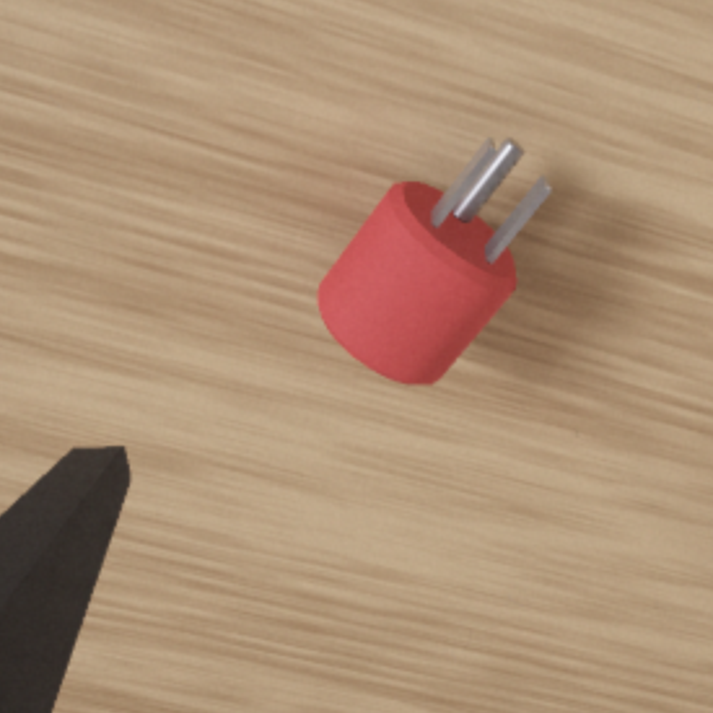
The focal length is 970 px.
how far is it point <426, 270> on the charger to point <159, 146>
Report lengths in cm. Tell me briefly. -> Somewhere around 6.5cm.
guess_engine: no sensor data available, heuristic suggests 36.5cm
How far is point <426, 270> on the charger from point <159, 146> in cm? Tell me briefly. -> 6.5cm or so.
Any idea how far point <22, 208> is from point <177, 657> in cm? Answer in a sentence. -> They're about 13.2cm apart.
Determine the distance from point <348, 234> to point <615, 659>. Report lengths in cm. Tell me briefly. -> Around 14.4cm, point to point.
